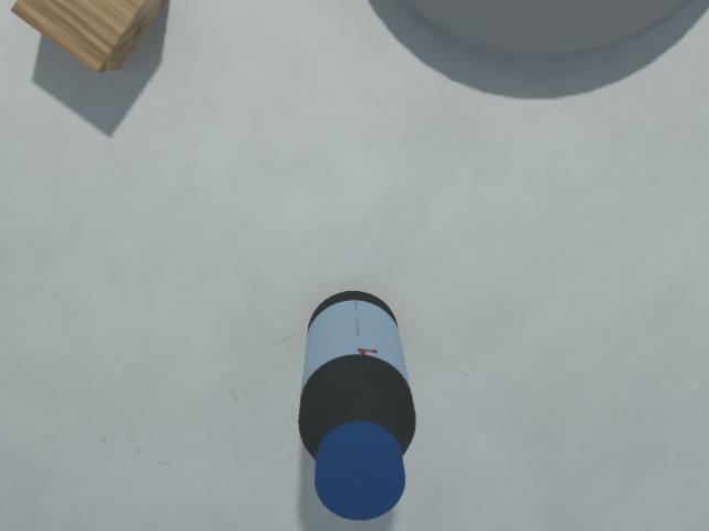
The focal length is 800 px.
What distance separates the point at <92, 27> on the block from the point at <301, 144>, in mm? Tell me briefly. Approximately 102 millimetres.
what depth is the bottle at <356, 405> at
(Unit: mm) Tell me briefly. Somewhere near 282 millimetres.
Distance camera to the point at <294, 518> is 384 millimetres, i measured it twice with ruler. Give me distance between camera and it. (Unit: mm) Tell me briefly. 384 millimetres.
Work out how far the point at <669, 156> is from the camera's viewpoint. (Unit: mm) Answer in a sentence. The depth is 340 millimetres.
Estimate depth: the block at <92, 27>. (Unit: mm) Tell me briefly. 287 millimetres.
